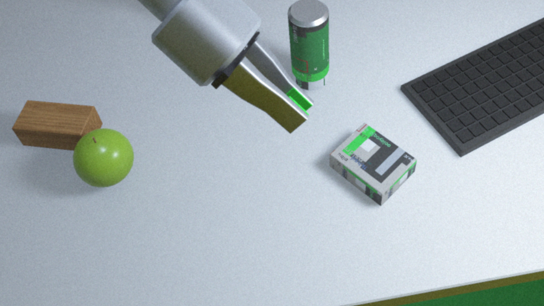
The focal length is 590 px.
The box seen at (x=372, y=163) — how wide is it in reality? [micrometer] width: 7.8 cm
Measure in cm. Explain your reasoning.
Actual span = 7.8 cm, as given
There's nothing to calculate: the width is 7.8 cm.
